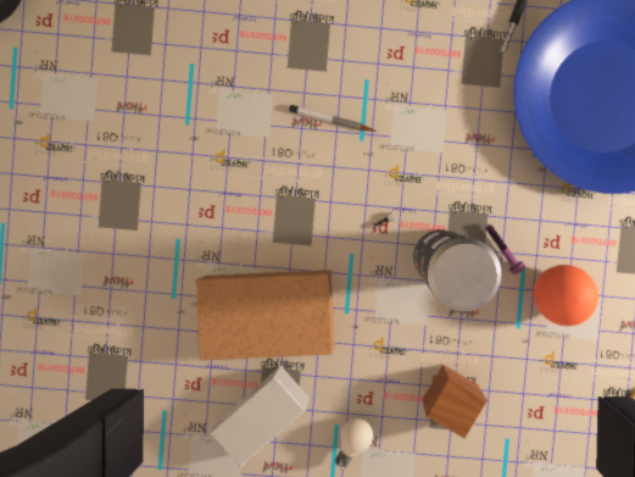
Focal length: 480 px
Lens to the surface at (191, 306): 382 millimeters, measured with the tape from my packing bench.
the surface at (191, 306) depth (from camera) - 382 millimeters
